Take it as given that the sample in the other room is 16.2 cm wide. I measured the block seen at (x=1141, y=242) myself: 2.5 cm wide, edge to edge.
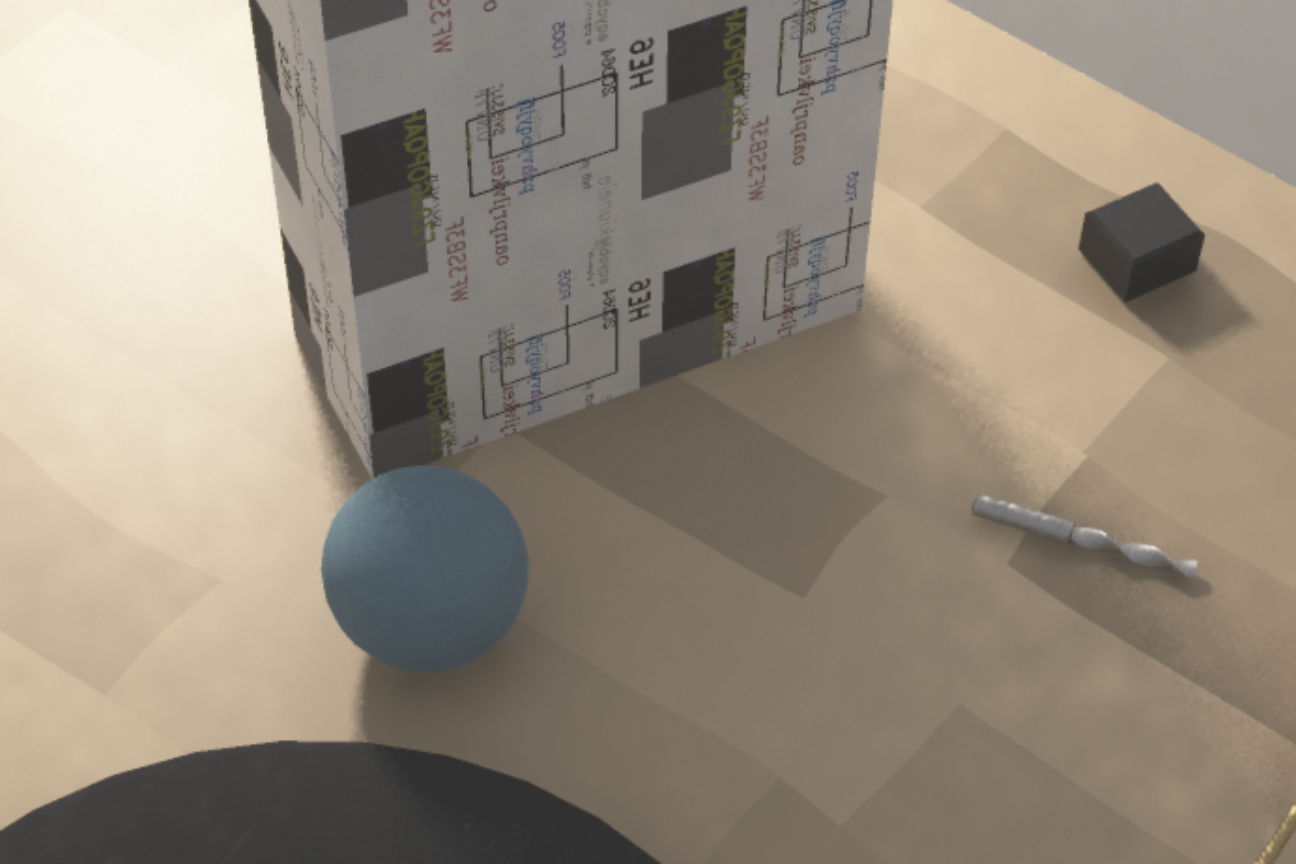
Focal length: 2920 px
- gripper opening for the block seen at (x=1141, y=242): 2.5 cm
